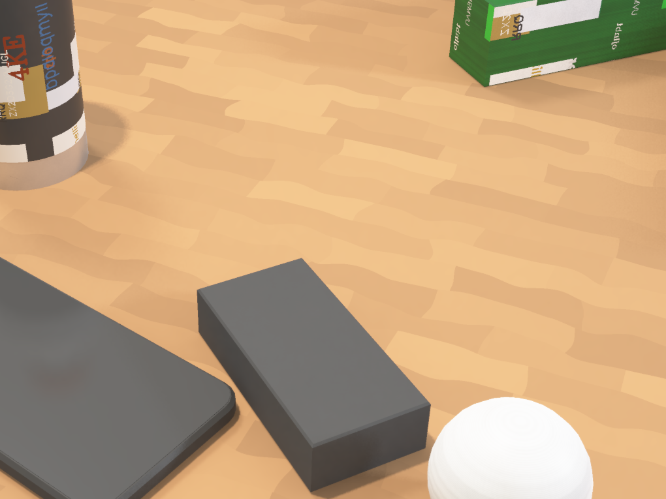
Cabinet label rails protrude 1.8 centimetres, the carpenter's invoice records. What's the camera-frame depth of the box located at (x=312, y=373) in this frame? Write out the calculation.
Physical size ≈ 4.9 cm
Edge pixels: (253, 409), (365, 330)
Size in pixels = √((365 − 253)² + (409 − 330)²) = 137 px
Focal length ≈ 1130 px
Depth = focal length × physical size ÷ size in pixels = 1130 × 4.9 ÷ 137 = 40.4 cm
